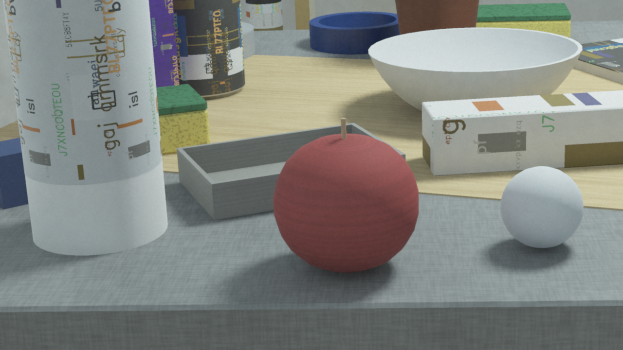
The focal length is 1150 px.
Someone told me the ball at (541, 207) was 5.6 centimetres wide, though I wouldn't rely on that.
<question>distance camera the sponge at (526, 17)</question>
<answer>About 110.3 centimetres.</answer>
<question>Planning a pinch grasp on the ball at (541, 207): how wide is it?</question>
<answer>About 4.2 centimetres.</answer>
